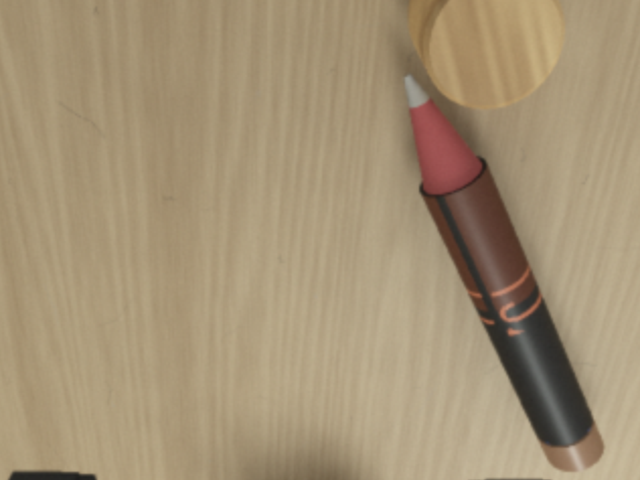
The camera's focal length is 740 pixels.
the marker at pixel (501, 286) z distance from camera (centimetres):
17.5
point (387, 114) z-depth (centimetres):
17.2
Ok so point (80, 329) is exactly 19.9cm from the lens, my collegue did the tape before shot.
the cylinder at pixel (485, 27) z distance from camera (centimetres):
13.6
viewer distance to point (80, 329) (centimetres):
19.9
